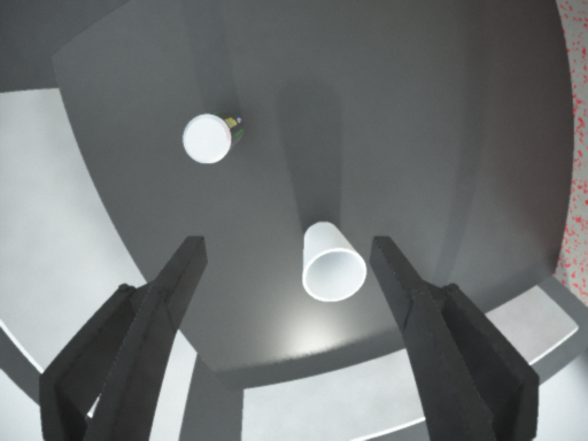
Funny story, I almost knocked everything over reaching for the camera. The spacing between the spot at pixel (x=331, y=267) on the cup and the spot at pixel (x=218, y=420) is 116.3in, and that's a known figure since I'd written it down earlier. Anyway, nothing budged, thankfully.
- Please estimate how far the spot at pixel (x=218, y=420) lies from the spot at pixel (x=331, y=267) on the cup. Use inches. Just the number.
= 116.3
